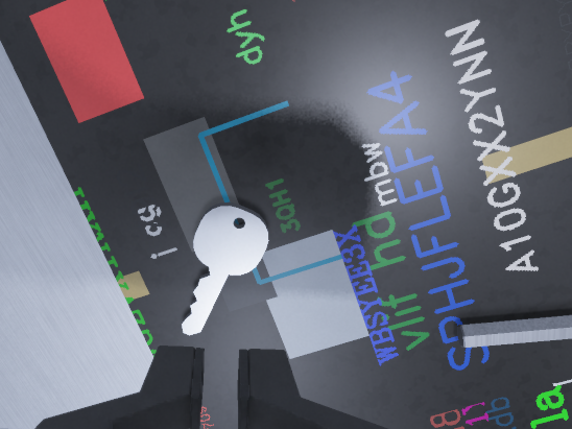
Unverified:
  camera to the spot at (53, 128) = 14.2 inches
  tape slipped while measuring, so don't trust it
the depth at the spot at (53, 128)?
It's about 7.7 inches away.
